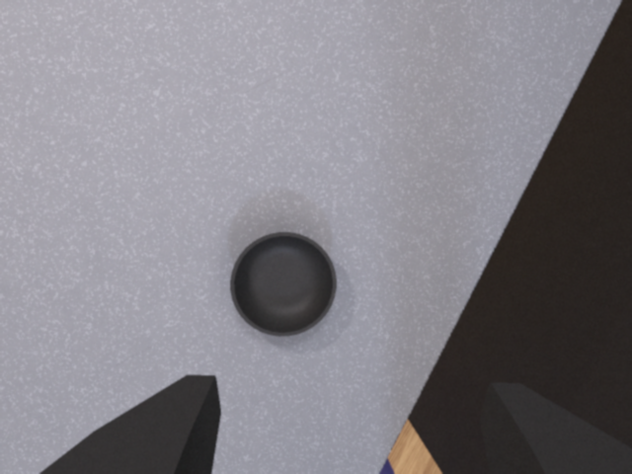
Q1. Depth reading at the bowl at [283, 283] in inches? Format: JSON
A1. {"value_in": 14.8}

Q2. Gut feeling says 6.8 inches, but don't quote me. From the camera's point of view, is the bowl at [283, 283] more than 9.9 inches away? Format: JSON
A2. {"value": true}

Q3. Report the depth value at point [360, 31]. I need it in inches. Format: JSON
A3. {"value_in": 14.4}

